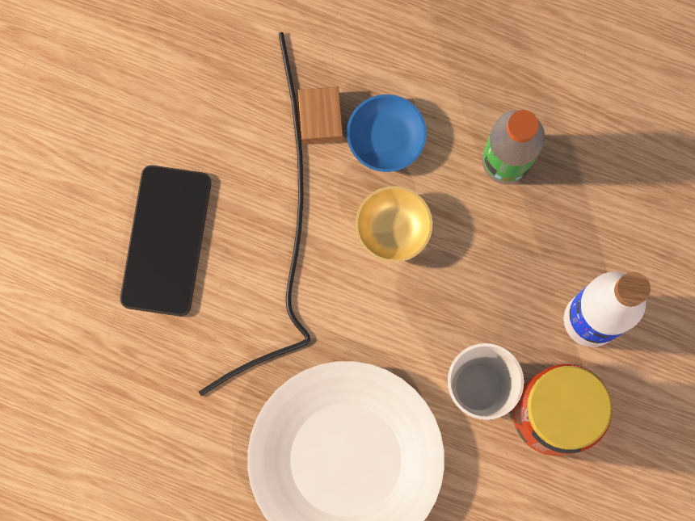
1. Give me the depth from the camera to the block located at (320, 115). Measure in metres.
1.53m.
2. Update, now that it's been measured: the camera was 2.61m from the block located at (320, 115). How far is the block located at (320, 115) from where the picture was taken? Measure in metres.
2.61m.
